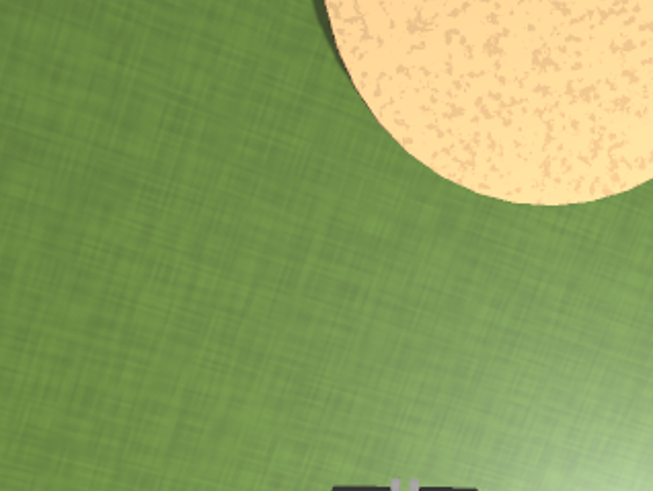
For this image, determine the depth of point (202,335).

20.5 cm

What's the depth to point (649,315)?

21.3 cm

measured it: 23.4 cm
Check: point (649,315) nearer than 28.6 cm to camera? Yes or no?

yes

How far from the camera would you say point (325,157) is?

22 cm

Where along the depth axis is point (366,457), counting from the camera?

23.4 cm

